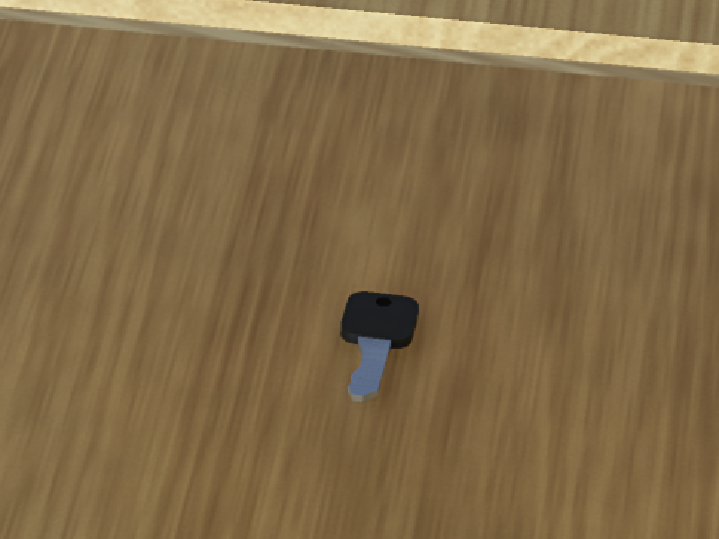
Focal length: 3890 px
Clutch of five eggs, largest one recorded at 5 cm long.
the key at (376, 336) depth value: 96 cm
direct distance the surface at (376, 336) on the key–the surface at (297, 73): 12 cm
